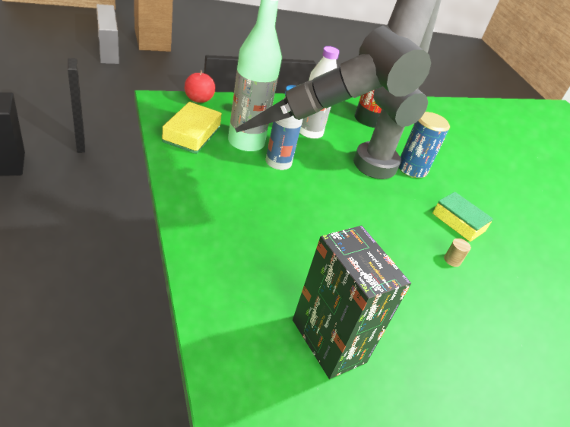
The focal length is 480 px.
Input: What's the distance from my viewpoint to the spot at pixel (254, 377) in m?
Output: ~0.597 m
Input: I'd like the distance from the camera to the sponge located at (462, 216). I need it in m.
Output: ~0.875 m
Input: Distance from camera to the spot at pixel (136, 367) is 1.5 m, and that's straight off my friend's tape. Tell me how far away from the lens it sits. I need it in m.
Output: 1.5 m
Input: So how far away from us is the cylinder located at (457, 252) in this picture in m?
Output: ~0.818 m
